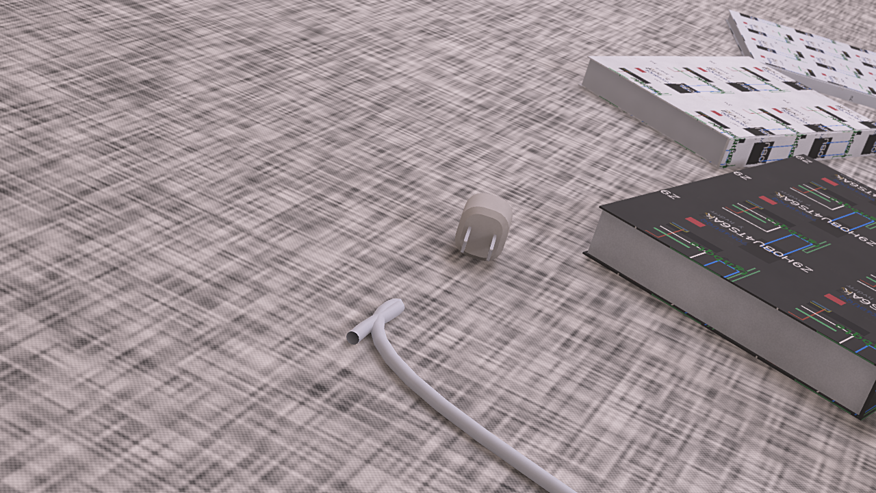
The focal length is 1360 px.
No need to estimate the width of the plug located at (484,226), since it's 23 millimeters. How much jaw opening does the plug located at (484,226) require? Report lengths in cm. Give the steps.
Physical size ≈ 2.3 cm (as stated)
There's nothing to calculate: the width is 2.3 cm.
